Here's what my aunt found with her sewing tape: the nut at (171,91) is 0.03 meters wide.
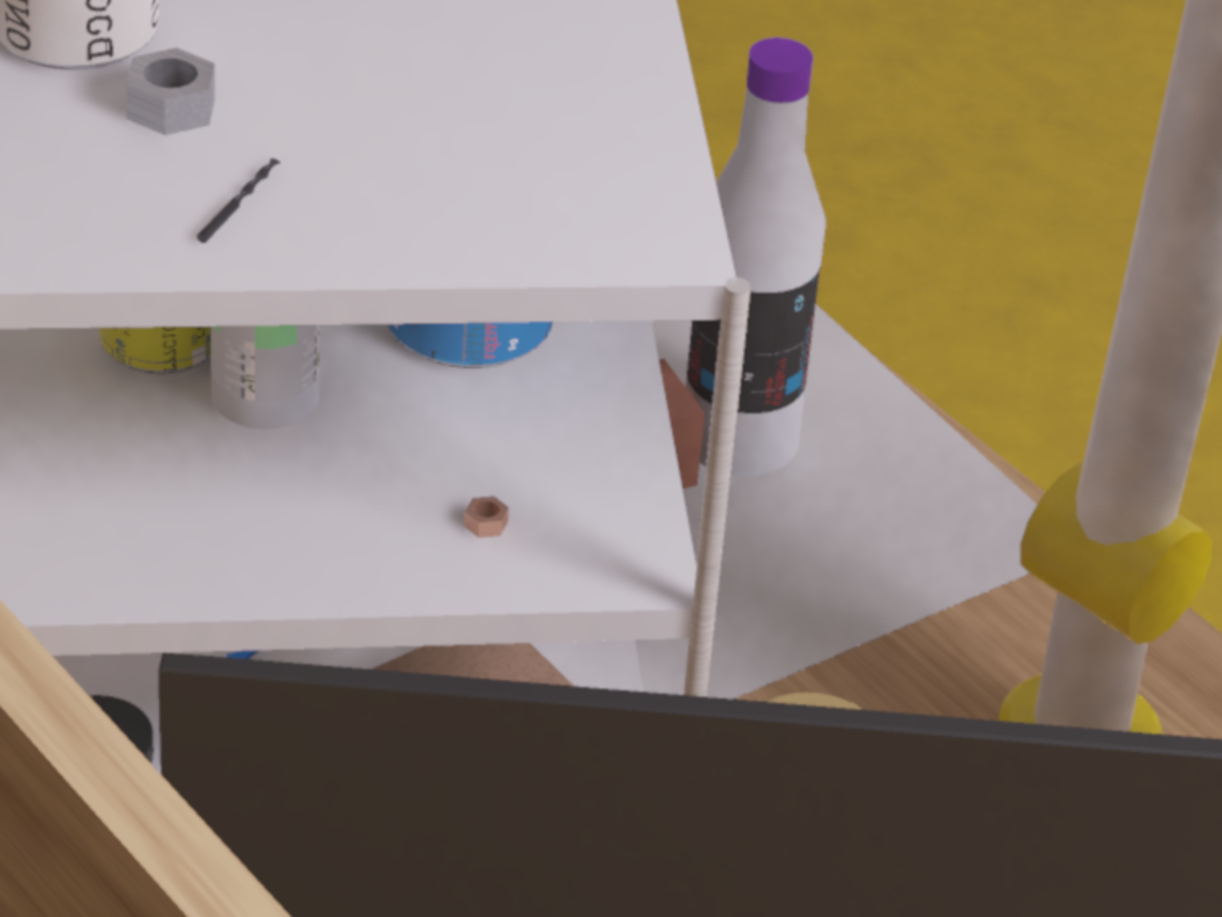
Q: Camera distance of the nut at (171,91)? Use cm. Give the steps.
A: Physical span = 3.0 cm (from the question)
Opposite edges: (127, 91), (215, 91)
Apparent span = 215 − 127 = 88 px
Focal length ≈ 3580 px
Depth = focal length × physical span / apparent span = 3580 × 3.0 / 88 = 122.0 cm
